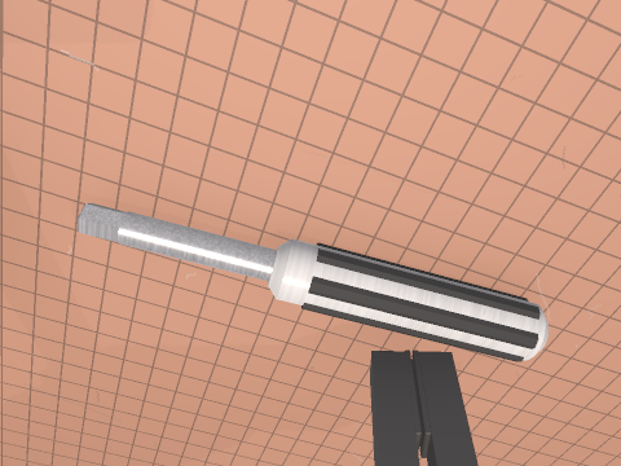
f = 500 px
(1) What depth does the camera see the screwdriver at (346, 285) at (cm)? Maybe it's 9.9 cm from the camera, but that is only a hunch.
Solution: Estimated at 12.5 cm.
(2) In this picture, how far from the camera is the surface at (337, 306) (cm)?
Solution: I'd estimate 12.7 cm.
